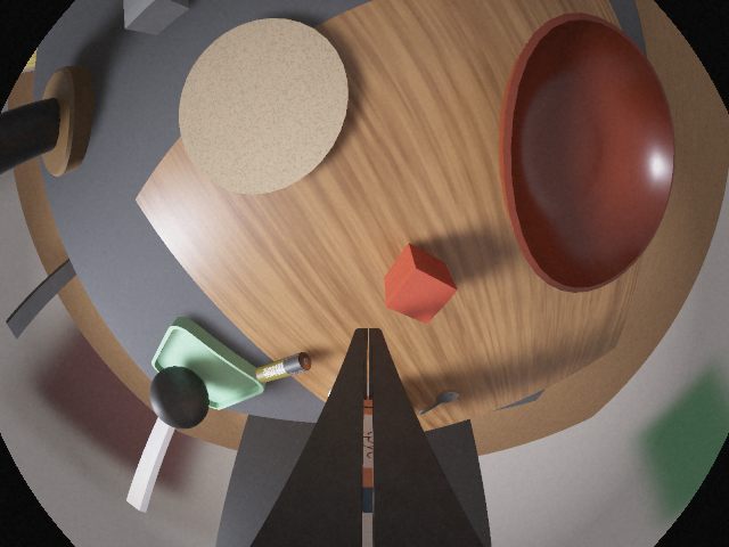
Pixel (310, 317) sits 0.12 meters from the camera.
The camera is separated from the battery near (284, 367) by 0.13 meters.
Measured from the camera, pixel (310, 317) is 0.12 meters away.
